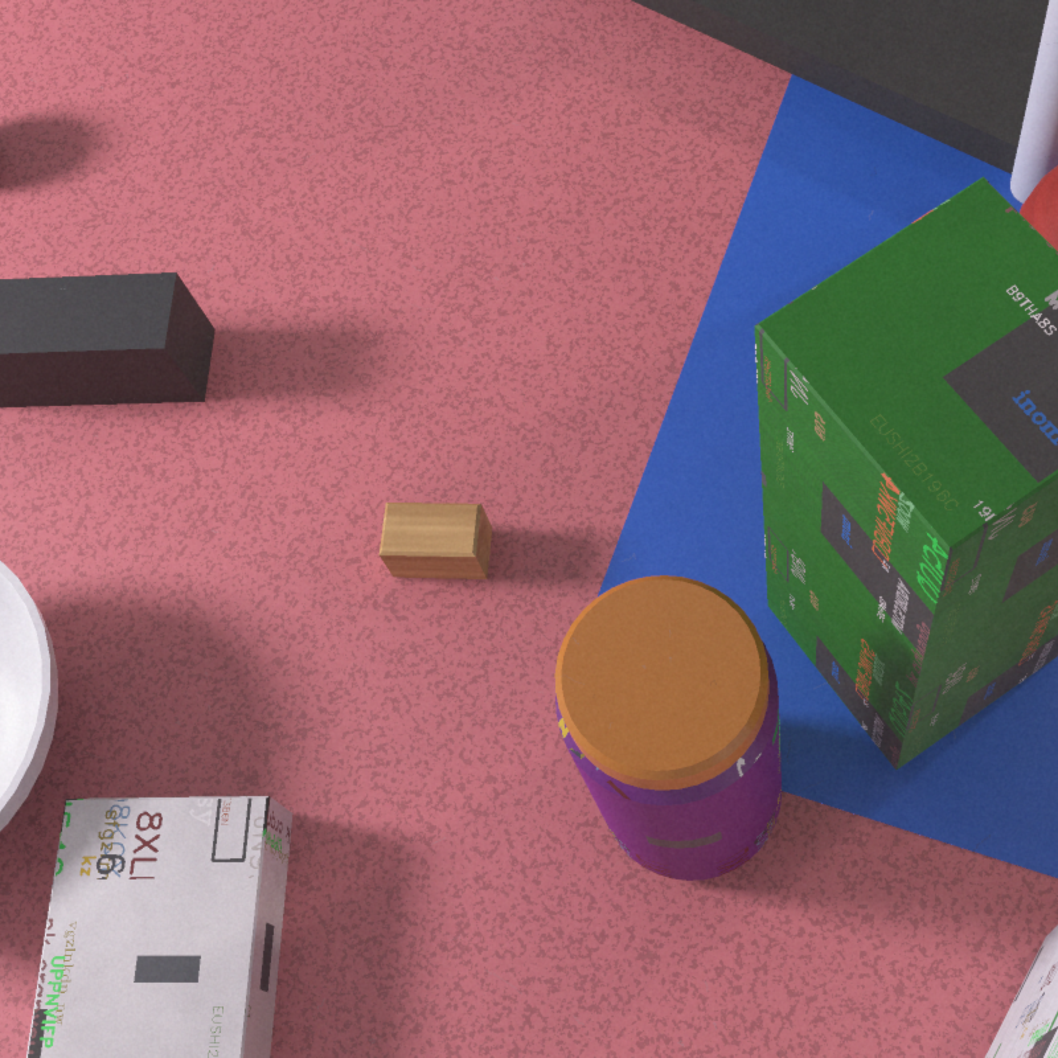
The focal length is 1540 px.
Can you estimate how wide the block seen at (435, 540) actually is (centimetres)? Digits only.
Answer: 3
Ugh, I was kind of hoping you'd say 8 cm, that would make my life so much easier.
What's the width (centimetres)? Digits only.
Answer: 3
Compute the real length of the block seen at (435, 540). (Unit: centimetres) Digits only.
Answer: 4
